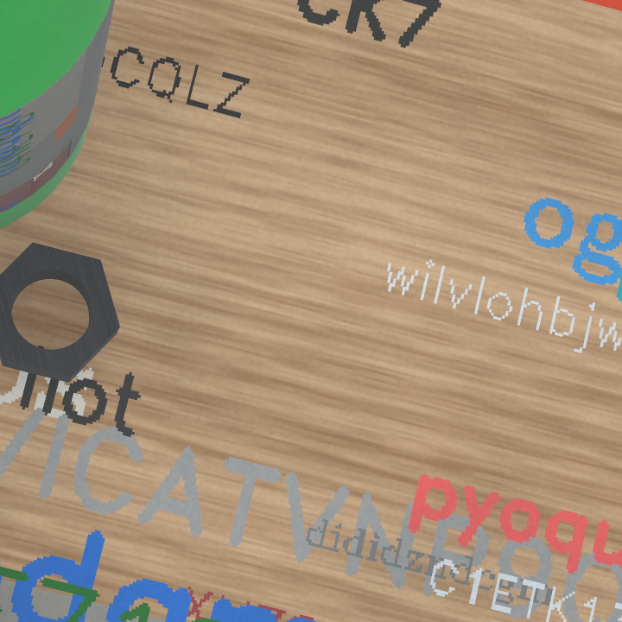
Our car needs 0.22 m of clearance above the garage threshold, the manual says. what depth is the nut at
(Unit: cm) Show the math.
Actual size ≈ 2.2 cm
Opposite edges: (1, 361), (101, 262)
Apparent size = √((101 - 1)² + (361 - 262)²) = 141 px
Focal length ≈ 1950 px
Depth = focal length · actual size / apparent size = 1950 · 2.2 / 141 = 30.4 cm
